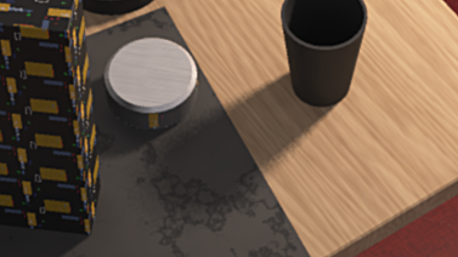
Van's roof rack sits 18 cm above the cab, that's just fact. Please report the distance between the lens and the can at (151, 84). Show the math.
True size: about 8.2 cm
Edges: (106, 86), (196, 81)
Apparent size = sqrt((196 - 106)^2 + (86 - 81)^2) = 90 px
Focal length: about 2180 px
Distance from the camera = focal length * true size / apparent size = 2180 * 8.2 / 90 = 198.6 cm
